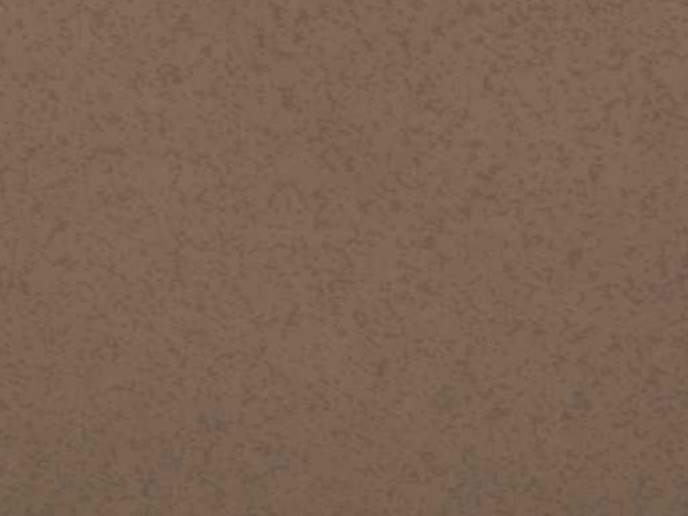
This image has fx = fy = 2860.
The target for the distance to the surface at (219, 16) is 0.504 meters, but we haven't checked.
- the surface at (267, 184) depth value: 0.531 meters
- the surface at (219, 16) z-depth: 0.506 meters
